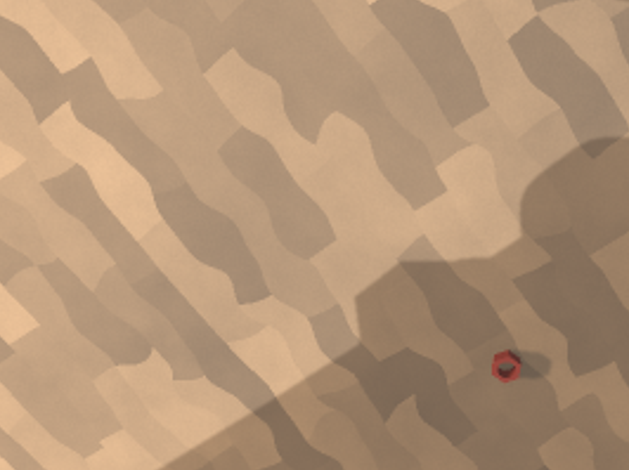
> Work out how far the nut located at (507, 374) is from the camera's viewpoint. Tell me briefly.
8.9 in.
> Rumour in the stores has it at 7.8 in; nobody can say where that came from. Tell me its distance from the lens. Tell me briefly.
Close to 8.9 in.
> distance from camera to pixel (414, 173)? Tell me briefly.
I'd say 8.3 in.
